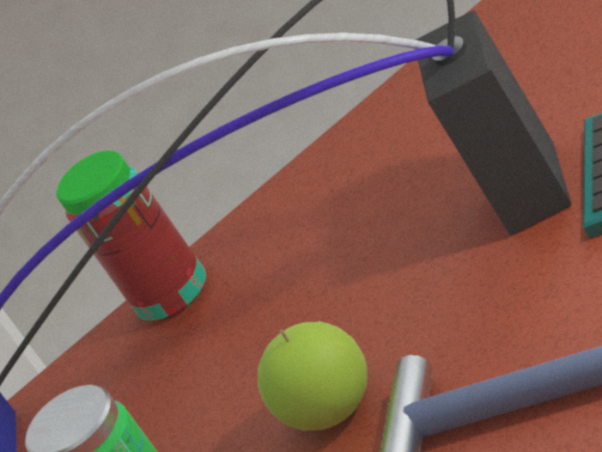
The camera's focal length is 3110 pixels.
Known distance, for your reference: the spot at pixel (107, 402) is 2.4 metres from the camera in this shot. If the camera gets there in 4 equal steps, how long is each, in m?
0.6
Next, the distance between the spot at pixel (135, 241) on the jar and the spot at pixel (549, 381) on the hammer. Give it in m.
0.47
